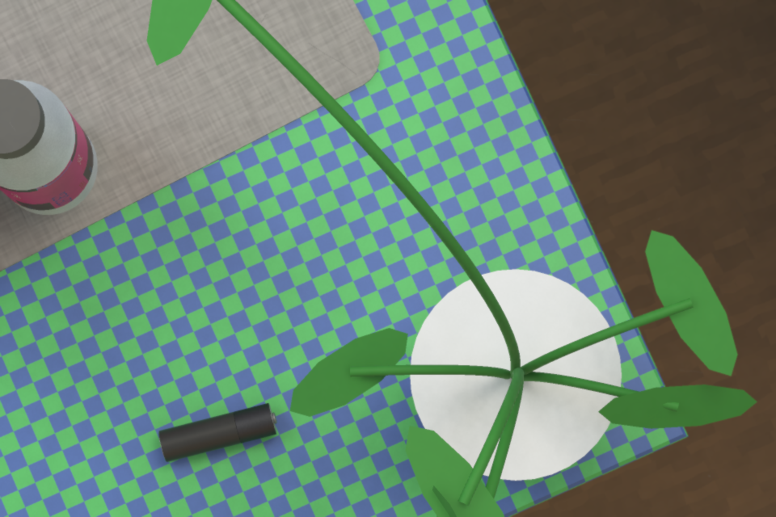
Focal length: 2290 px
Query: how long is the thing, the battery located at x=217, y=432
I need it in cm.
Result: 5.1
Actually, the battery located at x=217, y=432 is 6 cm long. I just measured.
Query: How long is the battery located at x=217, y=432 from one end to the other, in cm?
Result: 6
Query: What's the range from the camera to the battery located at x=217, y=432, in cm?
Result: 116.5
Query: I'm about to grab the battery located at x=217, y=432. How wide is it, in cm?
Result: 1.6
